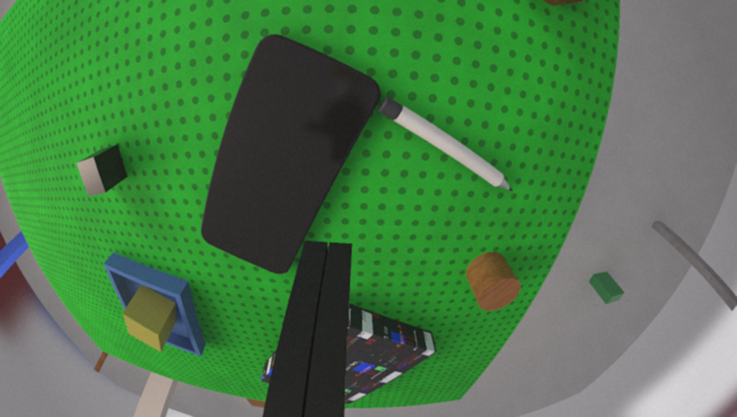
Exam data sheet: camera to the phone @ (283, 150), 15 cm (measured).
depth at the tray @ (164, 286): 19.5 cm
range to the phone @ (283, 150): 15 cm
